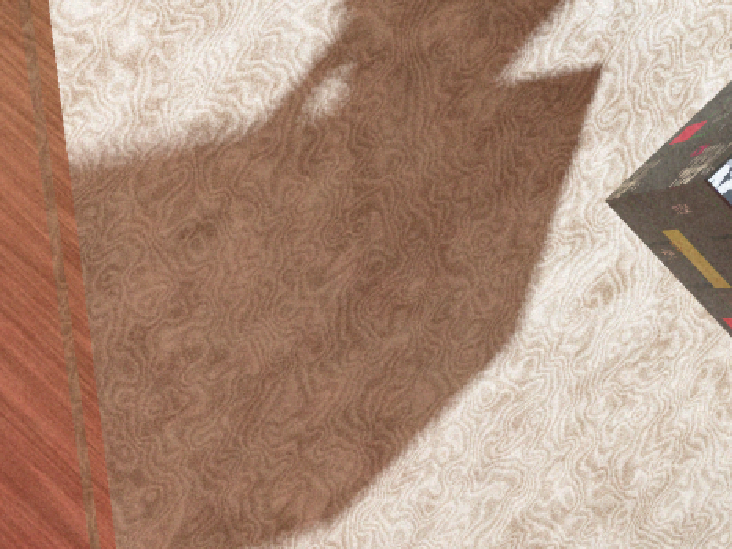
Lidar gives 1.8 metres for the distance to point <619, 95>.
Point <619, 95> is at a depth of 1.8 metres.
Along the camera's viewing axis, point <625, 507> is 2 metres out.
